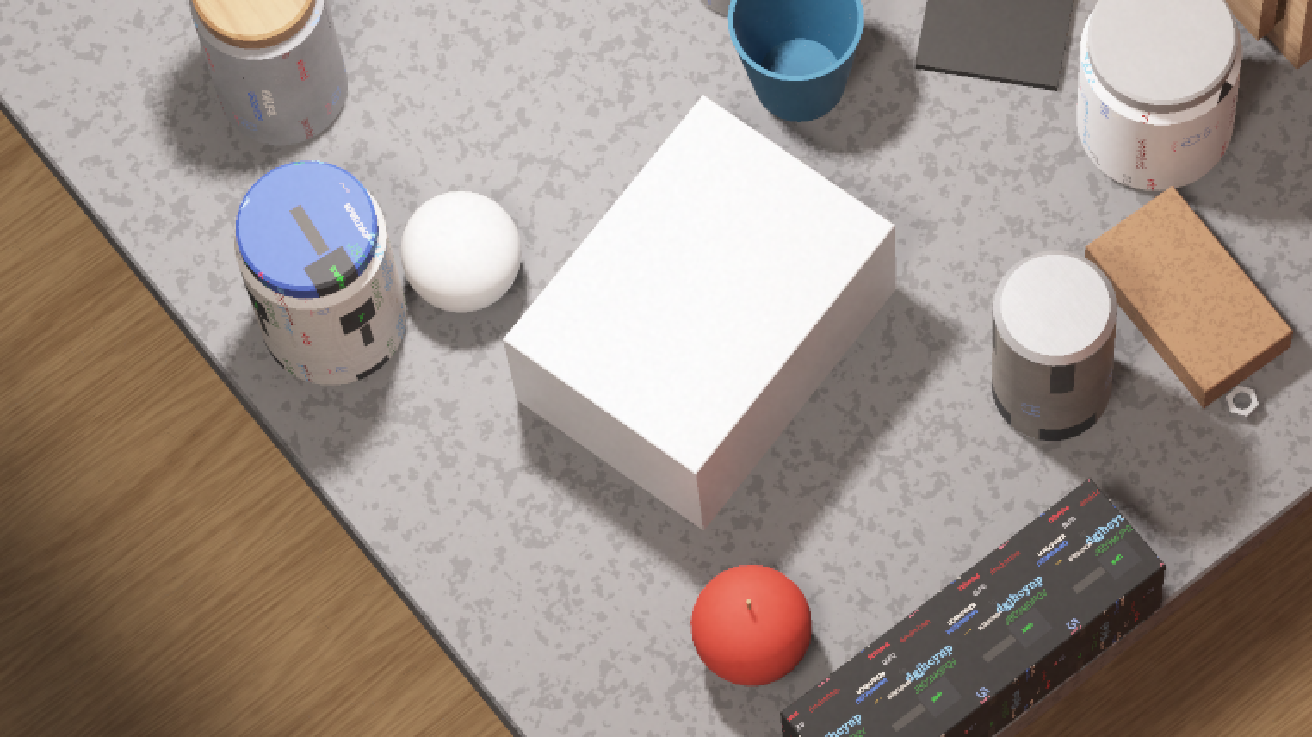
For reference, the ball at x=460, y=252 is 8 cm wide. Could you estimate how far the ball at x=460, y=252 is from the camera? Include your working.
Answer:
True span = 8.0 cm (given)
Opposite edges: (417, 208), (503, 294)
Apparent span = sqrt((503 - 417)**2 + (294 - 208)**2) = 122 px
Focal length ~ 5160 px
Depth = focal length * true span / apparent span = 5160 * 8.0 / 122 = 338.4 cm
